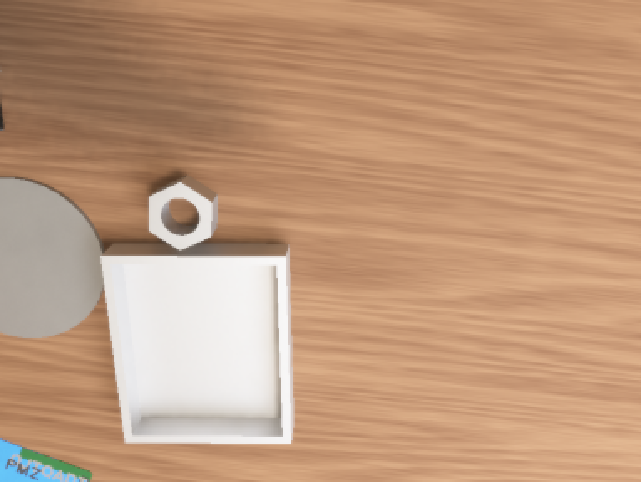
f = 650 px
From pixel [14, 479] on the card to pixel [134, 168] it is 223 millimeters.
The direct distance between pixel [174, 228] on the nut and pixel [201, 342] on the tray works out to 72 millimeters.
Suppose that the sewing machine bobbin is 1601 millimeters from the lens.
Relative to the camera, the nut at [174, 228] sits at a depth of 349 millimeters.
